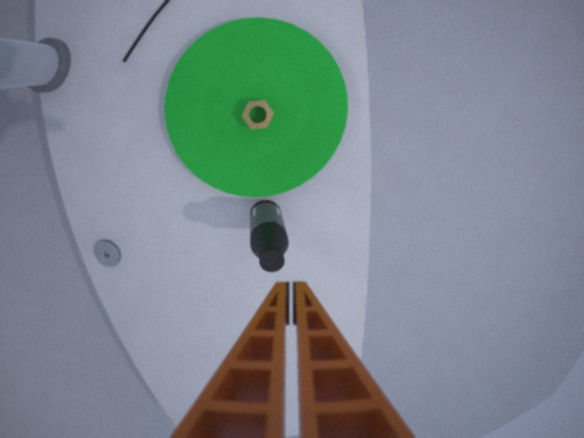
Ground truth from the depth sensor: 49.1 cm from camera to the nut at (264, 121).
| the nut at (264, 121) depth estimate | 49.1 cm |
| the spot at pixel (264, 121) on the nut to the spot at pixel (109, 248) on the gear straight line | 41.7 cm |
